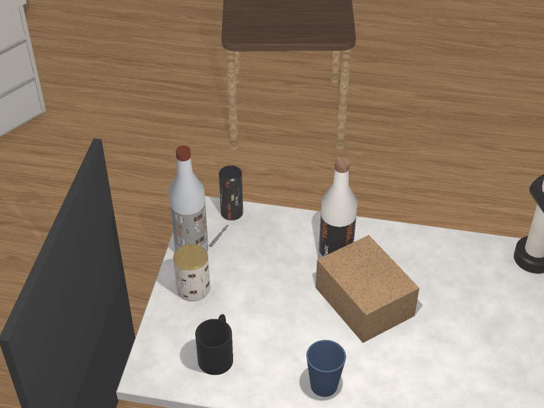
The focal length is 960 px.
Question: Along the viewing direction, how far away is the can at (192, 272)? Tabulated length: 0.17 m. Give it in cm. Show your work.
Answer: Physical span ≈ 17.0 cm (your figure)
Opposite edges: (189, 244), (193, 300)
Span in pixels = √((193 − 189)² + (300 − 244)²) = 56 px
Distance from the camera = focal length × physical span ÷ span in pixels = 960 × 17.0 ÷ 56 = 291.4 cm
